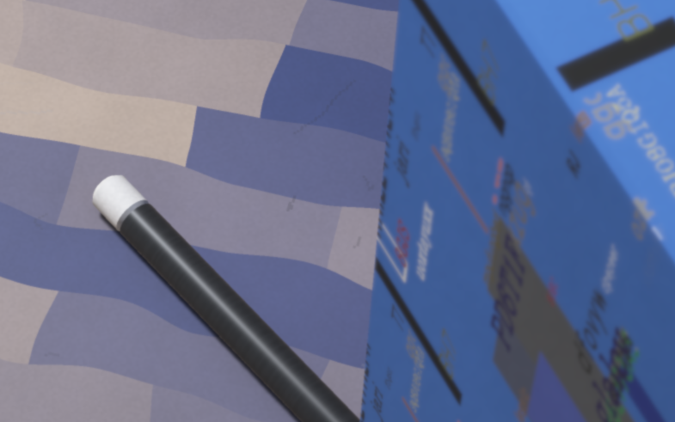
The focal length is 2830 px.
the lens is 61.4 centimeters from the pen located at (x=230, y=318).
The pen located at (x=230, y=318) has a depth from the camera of 61.4 centimeters.
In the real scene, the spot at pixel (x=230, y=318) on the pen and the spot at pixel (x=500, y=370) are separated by 20.4 centimeters, point to point.
